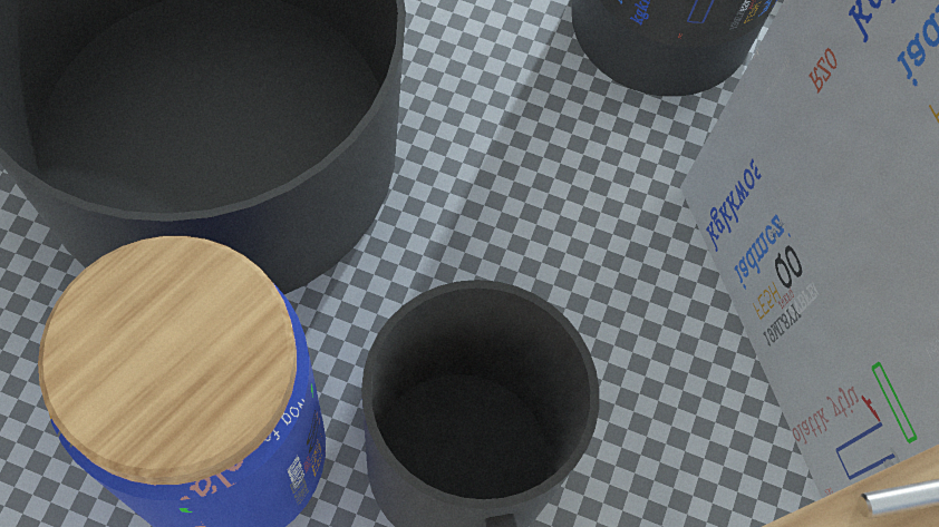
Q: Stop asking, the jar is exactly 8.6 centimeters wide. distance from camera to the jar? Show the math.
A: Actual size = 8.6 cm (given)
Edge pixels: (109, 490), (276, 287)
Size in the image = √((276 - 109)² + (490 - 287)²) = 263 px
Focal length ≈ 1080 px
Depth = focal length · actual size / size in the image = 1080 · 8.6 / 263 = 35.3 cm
